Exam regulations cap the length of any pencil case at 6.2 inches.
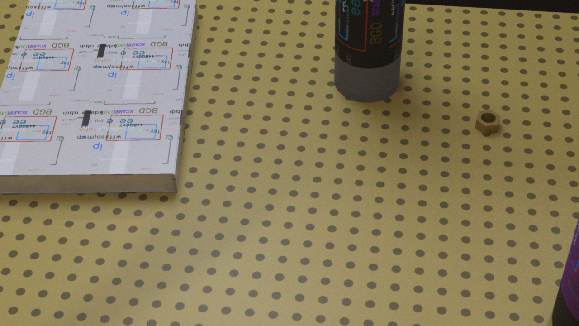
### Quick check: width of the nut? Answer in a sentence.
The nut has a width of 0.8 inches.

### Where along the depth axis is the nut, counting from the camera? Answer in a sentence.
The nut sits 34.3 inches from the camera.

